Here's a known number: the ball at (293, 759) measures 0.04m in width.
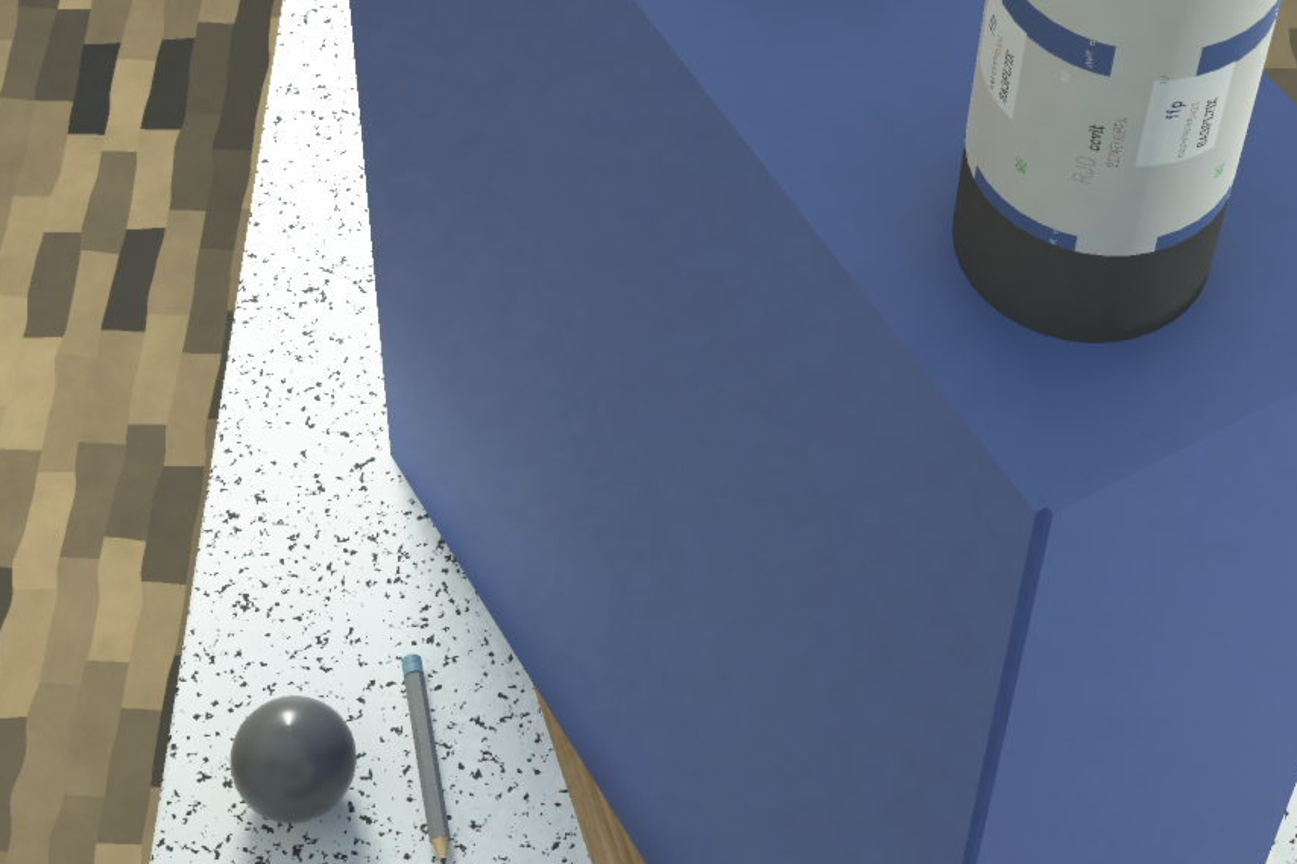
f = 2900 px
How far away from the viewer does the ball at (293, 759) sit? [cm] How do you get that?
Physical span ≈ 4.0 cm (as stated)
Edge pixels: (230, 759), (356, 759)
Span in pixels = 356 − 230 = 126 px
Depth = focal length × physical span / span in pixels = 2900 × 4.0 / 126 = 92.1 cm
